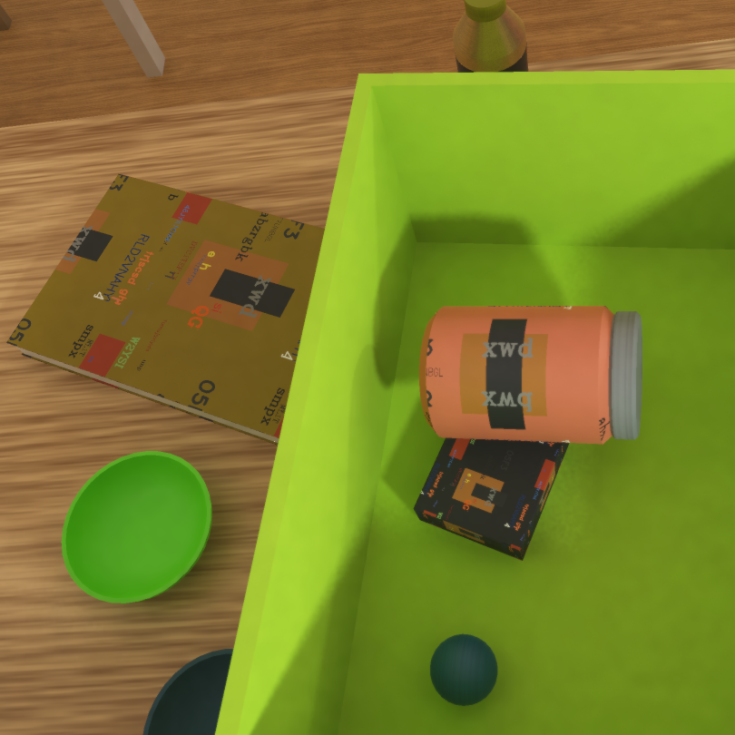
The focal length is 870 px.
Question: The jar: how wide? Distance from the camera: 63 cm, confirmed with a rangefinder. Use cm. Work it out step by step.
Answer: Distance ≈ 63.0 cm (as stated)
Edge pixels: (530, 306), (530, 440)
Size in the image = 440 - 306 = 134 px
Real size = distance × size in the image / focal length = 63.0 × 134 / 870 = 9.7 cm
